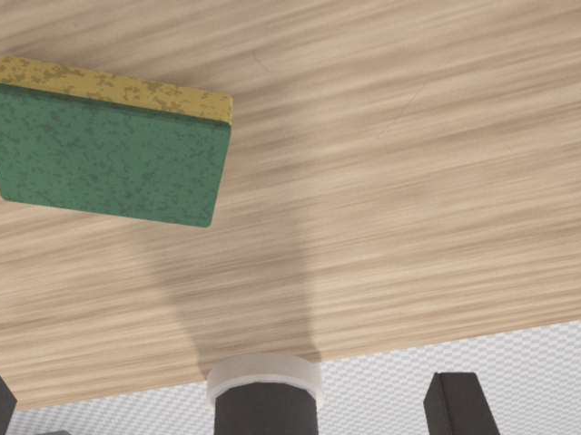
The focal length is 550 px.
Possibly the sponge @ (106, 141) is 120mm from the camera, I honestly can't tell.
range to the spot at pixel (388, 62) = 230mm
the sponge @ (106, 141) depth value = 221mm
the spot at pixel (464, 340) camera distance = 2040mm
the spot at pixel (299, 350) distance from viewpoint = 401mm
